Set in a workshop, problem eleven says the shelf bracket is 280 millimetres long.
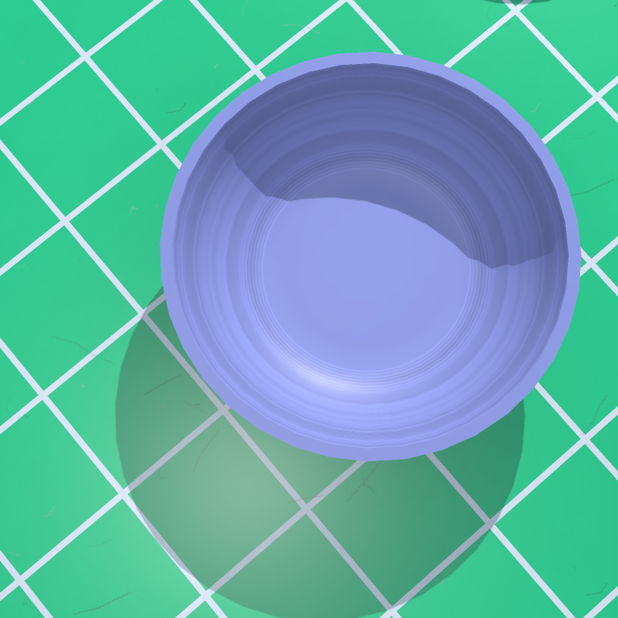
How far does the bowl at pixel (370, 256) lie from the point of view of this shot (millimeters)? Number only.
292
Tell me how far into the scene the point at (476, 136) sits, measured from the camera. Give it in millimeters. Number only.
287
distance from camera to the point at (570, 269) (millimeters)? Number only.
271
